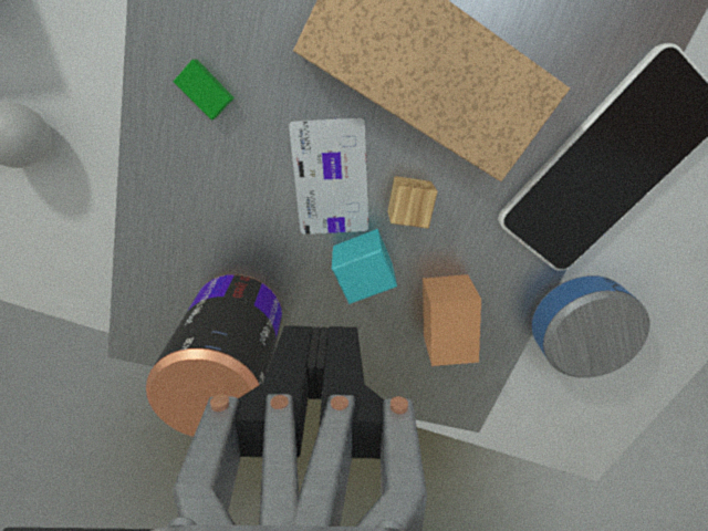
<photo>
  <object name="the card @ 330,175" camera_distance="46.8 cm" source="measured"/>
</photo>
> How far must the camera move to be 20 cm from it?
Going by the figure you gave, it's 26.8 cm.
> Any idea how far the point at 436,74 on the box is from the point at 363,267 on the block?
The straight-line distance between the point at 436,74 on the box and the point at 363,267 on the block is 18.8 cm.
